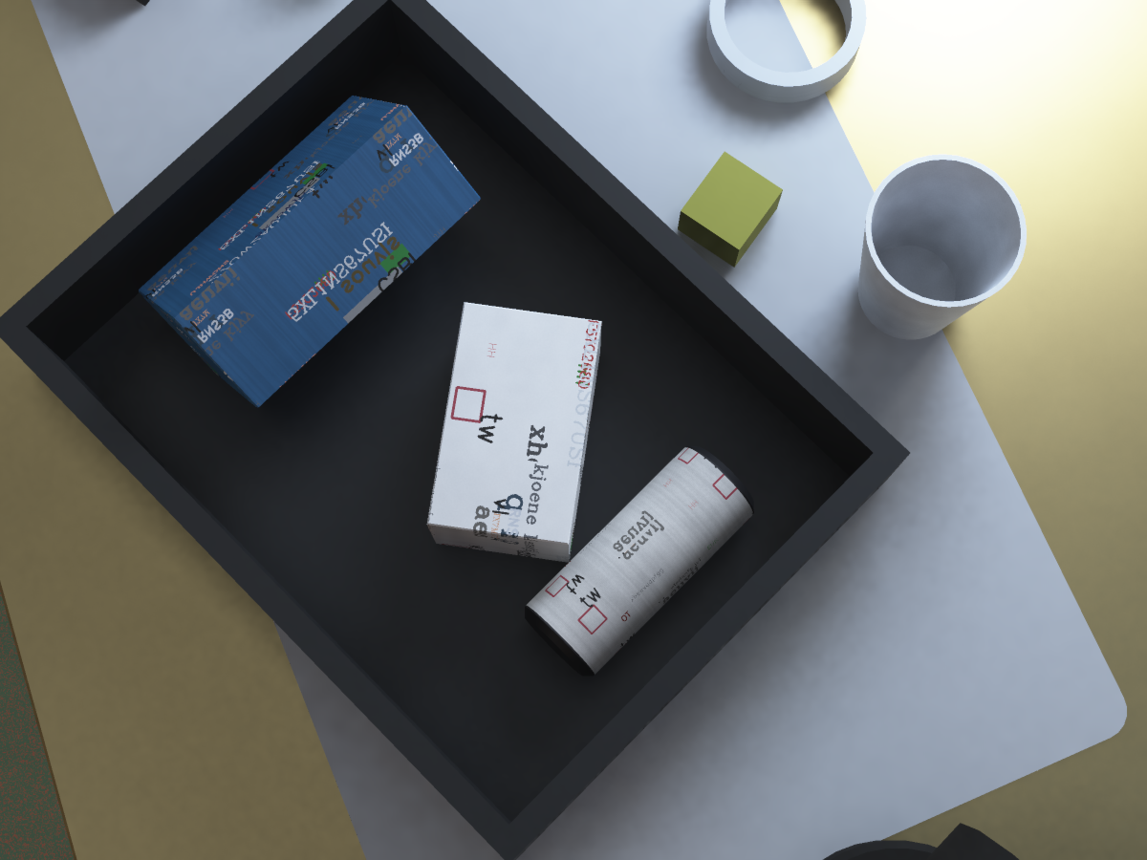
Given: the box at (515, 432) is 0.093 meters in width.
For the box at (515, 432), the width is 0.093 meters.
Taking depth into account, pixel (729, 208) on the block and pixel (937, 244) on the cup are 0.149 meters apart.
